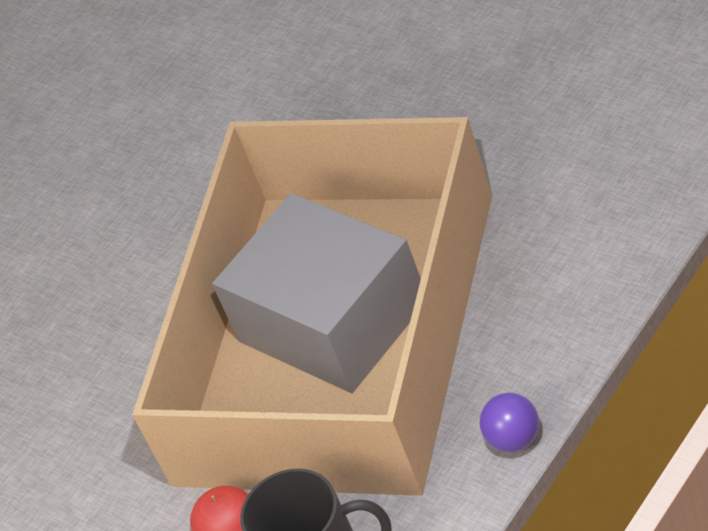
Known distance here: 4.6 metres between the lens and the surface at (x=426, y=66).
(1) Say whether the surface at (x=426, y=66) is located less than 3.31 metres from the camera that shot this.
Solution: no
